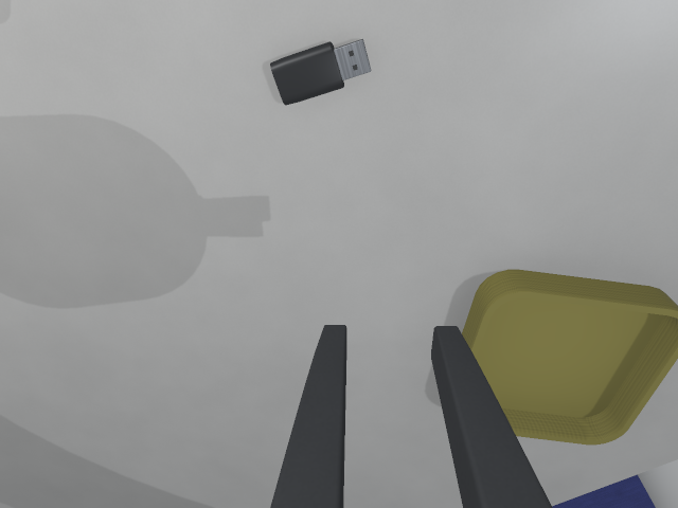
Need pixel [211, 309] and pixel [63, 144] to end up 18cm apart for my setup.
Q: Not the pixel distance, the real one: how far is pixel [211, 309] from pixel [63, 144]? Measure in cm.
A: 10.9
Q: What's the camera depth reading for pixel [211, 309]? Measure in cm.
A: 25
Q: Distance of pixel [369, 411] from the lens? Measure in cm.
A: 28.6
